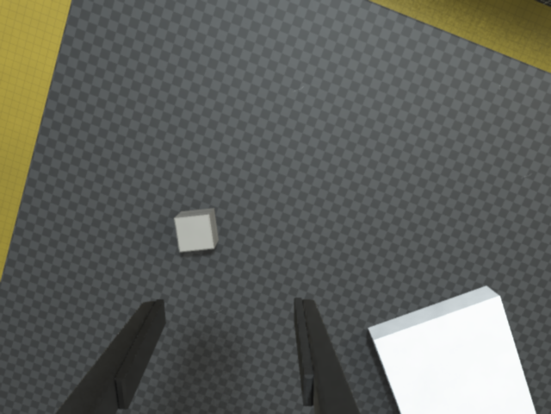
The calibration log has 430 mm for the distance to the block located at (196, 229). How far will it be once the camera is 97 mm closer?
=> 333 mm
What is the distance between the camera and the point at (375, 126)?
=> 446 mm
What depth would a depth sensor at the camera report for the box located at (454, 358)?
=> 463 mm
